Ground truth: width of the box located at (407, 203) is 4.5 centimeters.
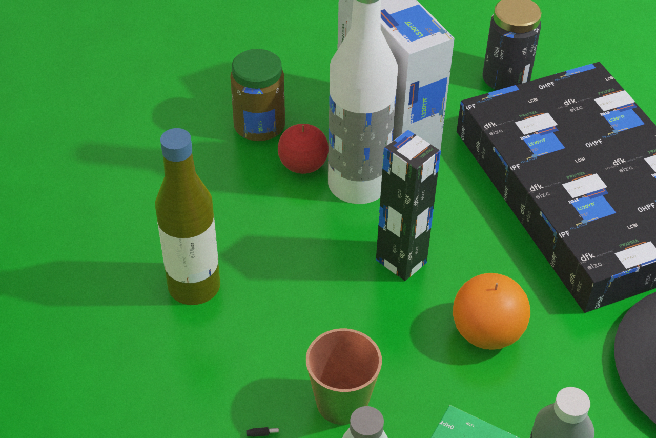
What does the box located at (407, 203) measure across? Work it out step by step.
Actual size = 4.5 cm (your figure)
So the width is 4.5 cm.
